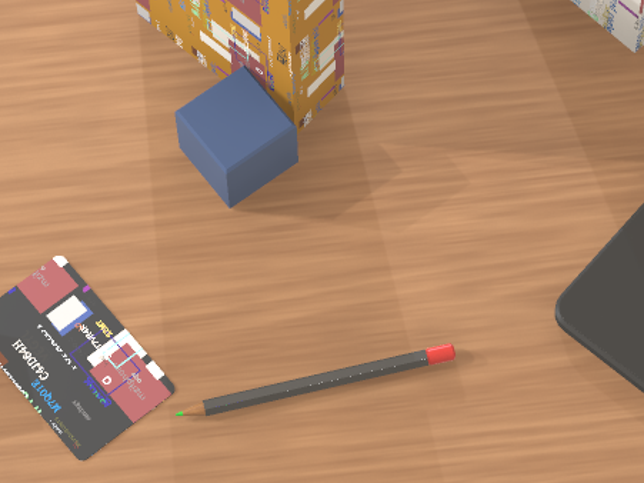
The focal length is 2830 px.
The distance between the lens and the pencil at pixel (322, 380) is 1.25 m.
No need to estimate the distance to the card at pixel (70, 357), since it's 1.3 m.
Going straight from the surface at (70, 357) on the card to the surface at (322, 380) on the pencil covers 0.12 m.
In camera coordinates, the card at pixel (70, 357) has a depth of 1.3 m.
